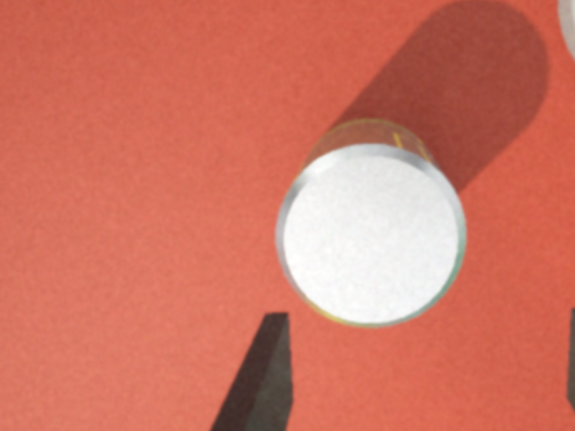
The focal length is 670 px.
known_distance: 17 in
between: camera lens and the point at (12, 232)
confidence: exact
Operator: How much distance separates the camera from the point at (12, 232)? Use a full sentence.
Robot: The range from the camera to the point at (12, 232) is 17 in.
